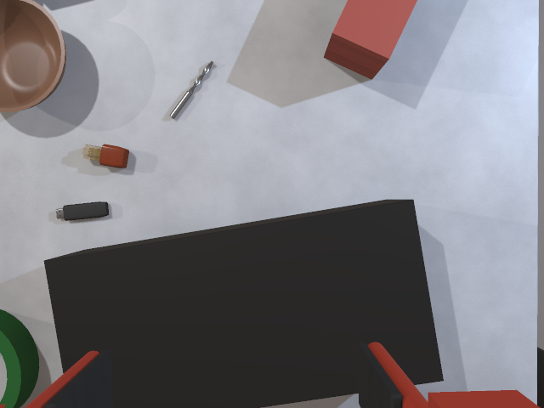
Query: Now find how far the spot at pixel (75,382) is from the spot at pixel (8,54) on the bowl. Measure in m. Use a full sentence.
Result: The Euclidean distance from the spot at pixel (8,54) on the bowl to the spot at pixel (75,382) measures 0.334 m.
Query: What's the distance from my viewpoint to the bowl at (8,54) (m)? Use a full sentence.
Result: The range from the camera to the bowl at (8,54) is 0.316 m.
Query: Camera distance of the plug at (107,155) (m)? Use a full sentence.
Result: The camera is separated from the plug at (107,155) by 0.309 m.
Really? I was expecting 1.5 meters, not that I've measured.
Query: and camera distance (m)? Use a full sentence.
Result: The distance between the lens and the plug at (107,155) is 0.309 m.
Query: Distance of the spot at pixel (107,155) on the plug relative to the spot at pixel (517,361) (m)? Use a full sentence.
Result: In the real scene, the spot at pixel (107,155) on the plug and the spot at pixel (517,361) are separated by 0.372 m, point to point.
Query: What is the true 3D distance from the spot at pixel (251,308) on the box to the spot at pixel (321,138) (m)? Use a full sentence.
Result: A straight line from the spot at pixel (251,308) on the box to the spot at pixel (321,138) would be 0.148 m long.
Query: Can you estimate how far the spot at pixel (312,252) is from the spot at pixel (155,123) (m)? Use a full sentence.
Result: The vector from the spot at pixel (155,123) to the spot at pixel (312,252) has a length of 0.17 m.
